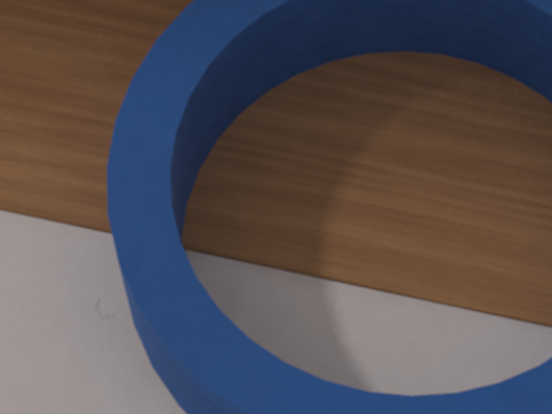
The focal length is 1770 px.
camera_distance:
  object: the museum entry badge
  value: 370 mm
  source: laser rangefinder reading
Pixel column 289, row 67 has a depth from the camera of 313 mm.
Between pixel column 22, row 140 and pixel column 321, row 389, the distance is 81 mm.
